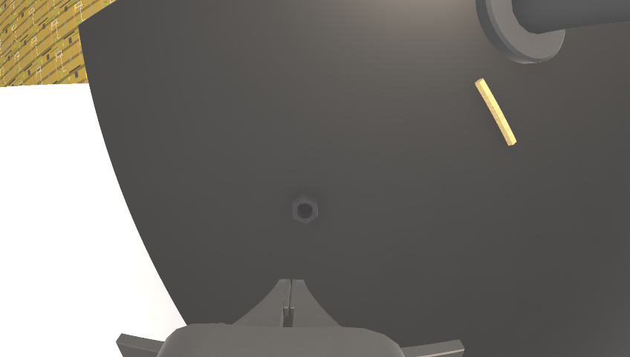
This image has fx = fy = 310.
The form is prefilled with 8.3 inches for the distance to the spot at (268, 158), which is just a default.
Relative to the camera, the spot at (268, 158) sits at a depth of 9.4 inches.
